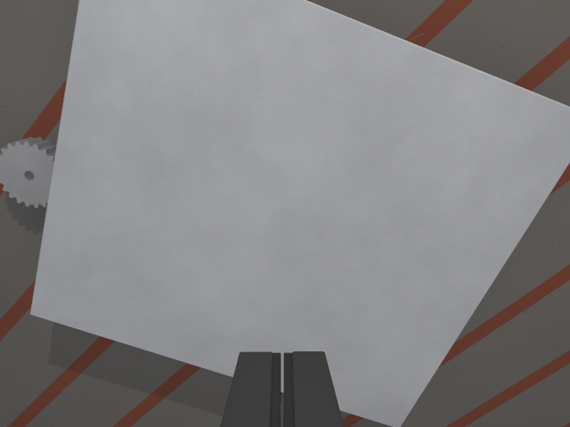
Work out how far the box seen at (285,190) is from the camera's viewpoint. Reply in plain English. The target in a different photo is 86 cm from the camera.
Around 22 cm.
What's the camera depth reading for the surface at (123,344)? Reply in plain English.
30.3 cm or so.
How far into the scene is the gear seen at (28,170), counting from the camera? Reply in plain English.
It's about 24.3 cm away.
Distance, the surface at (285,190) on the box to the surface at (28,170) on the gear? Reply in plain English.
Somewhere around 15.4 cm.
